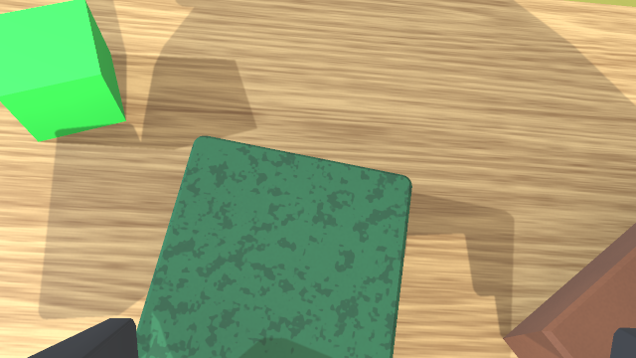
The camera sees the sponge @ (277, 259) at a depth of 12.8 centimetres.
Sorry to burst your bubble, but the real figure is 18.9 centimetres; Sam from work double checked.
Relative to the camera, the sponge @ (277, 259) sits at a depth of 18.9 centimetres.
